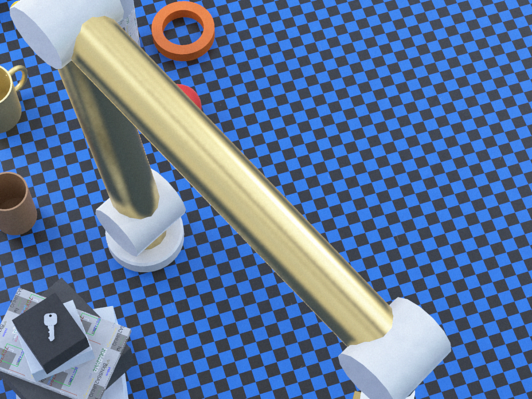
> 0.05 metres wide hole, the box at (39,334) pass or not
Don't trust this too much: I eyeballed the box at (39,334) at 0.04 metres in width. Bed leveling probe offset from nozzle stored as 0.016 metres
no
